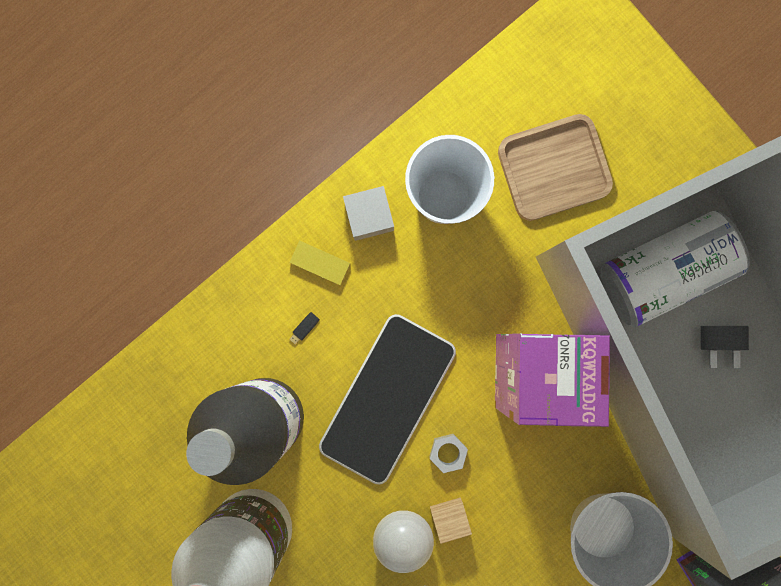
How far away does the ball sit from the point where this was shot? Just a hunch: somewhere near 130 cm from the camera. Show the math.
Real span: about 5.5 cm
Edges: (373, 541), (433, 541)
Apparent span = 433 - 373 = 60 px
Focal length: about 1030 px
Distance from the camera = focal length * real span / apparent span = 1030 * 5.5 / 60 = 94.4 cm
